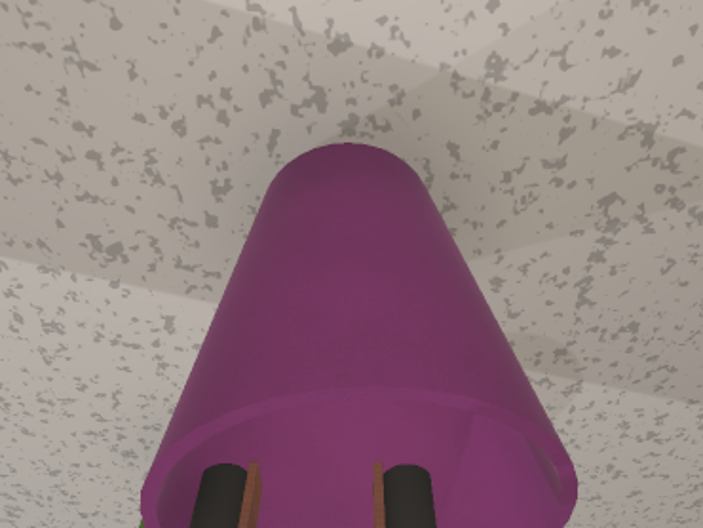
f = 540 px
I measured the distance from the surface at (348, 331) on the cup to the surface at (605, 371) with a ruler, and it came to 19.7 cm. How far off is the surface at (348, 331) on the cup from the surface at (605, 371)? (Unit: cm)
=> 19.7 centimetres.
